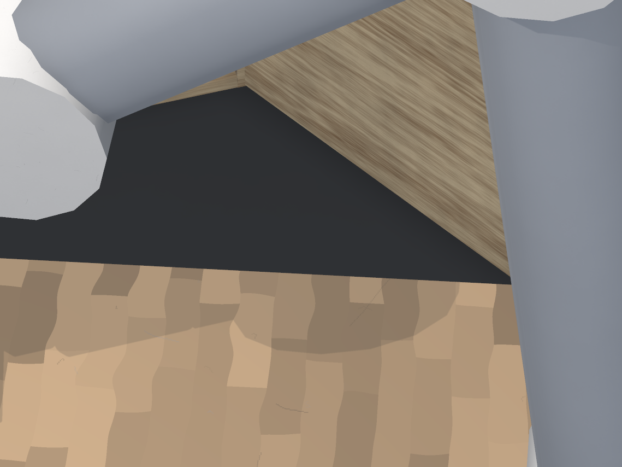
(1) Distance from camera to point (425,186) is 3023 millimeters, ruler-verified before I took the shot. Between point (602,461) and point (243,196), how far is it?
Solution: 1754 millimeters
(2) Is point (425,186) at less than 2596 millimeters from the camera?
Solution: Nope
